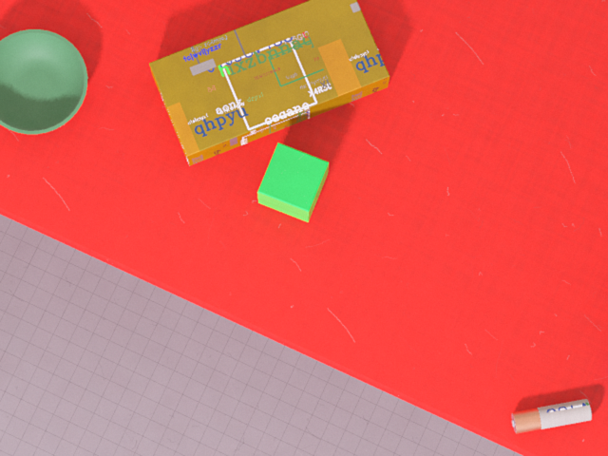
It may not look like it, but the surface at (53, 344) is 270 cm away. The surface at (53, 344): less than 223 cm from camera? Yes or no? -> no
